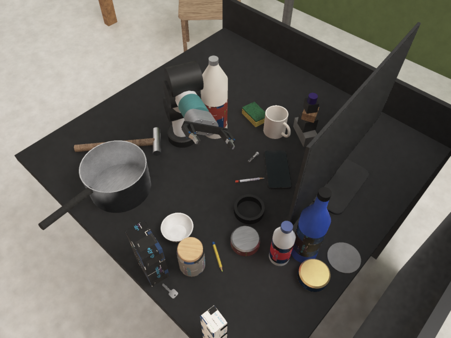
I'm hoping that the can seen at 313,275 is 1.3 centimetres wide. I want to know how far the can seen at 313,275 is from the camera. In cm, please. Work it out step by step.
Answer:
Actual size ~ 8.2 cm
Endpoints: (299, 268), (328, 282)
Apparent size = sqrt((328 - 299)**2 + (282 - 268)**2) = 32 px
Focal length ~ 390 px
Depth = focal length * actual size / apparent size = 390 * 8.2 / 32 = 99.9 cm
